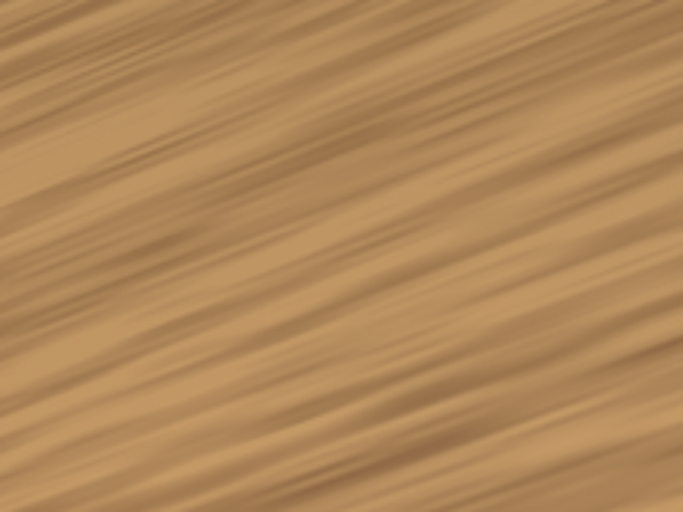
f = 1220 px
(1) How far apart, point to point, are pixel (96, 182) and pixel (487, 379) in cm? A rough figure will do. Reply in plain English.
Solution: Pixel (96, 182) and pixel (487, 379) are 10 cm apart.
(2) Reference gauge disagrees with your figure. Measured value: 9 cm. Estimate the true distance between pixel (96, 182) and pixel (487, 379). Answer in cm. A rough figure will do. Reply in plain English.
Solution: Taking depth into account, pixel (96, 182) and pixel (487, 379) are 9 cm apart.
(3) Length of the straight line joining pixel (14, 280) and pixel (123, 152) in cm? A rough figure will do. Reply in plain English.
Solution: Straight-line distance, pixel (14, 280) to pixel (123, 152): 3 cm.
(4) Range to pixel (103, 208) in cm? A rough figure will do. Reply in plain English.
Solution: The camera depth at pixel (103, 208) is 24 cm.
